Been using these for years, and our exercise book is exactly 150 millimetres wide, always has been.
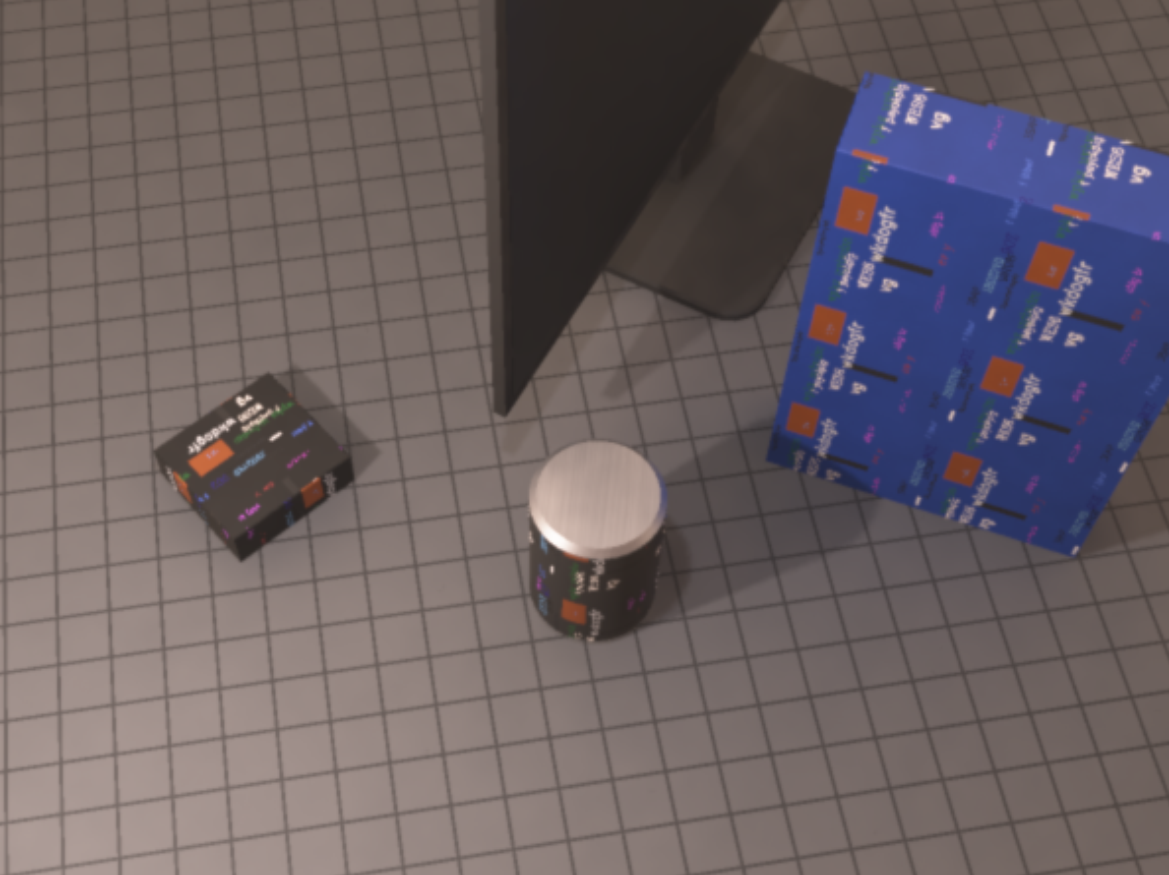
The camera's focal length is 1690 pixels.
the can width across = 70 millimetres
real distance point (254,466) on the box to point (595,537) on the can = 232 millimetres
